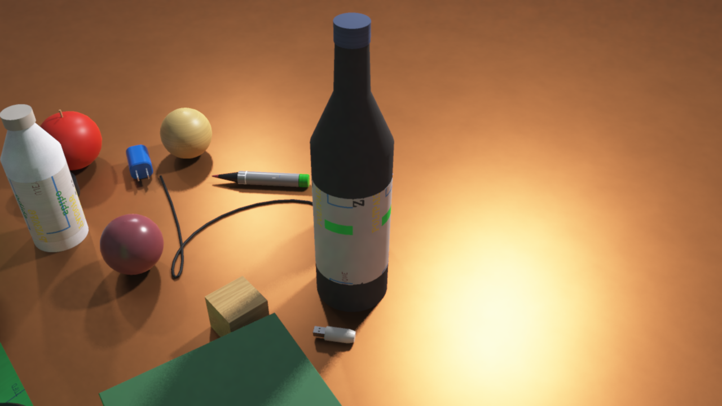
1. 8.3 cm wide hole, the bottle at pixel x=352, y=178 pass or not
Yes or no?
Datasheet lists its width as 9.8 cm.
No
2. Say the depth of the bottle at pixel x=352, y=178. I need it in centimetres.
78.3 cm
